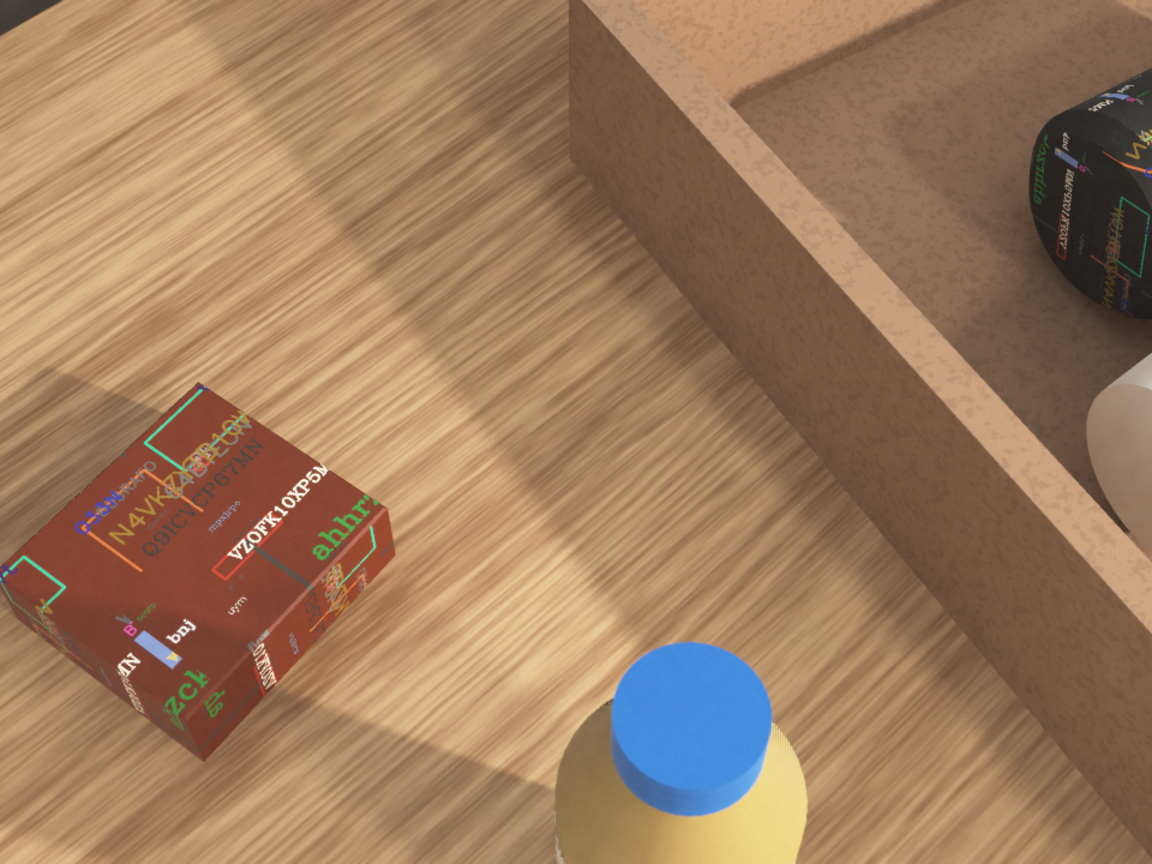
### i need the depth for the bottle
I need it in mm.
316 millimeters

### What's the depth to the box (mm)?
457 millimeters

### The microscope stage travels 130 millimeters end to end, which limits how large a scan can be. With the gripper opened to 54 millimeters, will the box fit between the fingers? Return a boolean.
False

